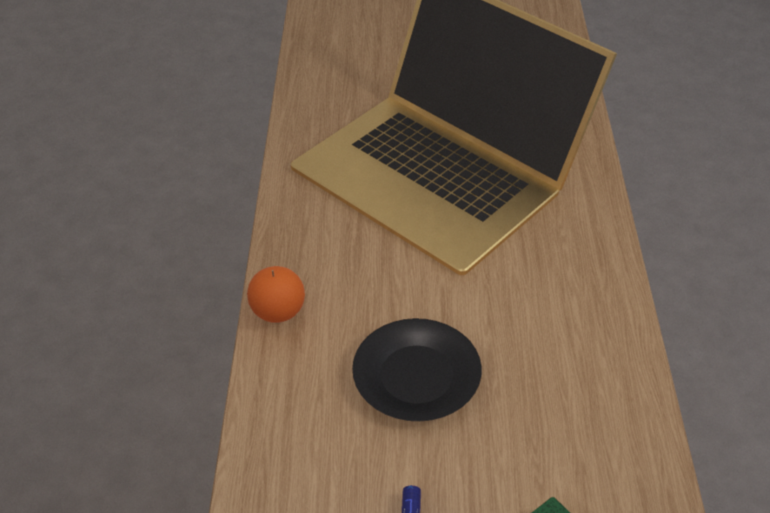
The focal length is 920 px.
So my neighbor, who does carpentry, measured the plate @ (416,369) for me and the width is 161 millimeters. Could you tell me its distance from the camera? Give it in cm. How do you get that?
Real span = 16.1 cm (as stated)
Endpoints: (352, 369), (481, 369)
Apparent span = 481 - 352 = 129 px
Depth = focal length × real span / apparent span = 920 × 16.1 / 129 = 114.8 cm
